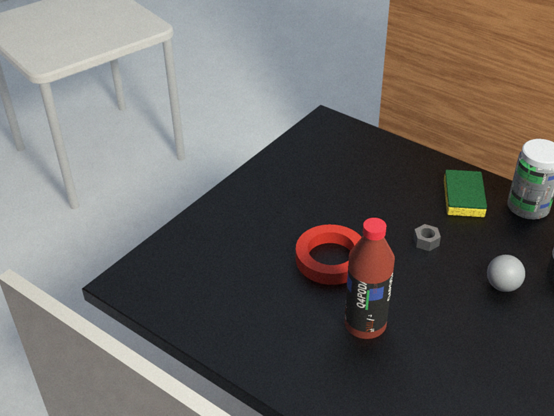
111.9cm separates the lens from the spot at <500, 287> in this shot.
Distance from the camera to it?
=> 111.9cm
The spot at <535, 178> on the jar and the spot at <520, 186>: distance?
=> 3.5cm
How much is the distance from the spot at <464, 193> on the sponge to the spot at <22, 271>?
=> 129.7cm
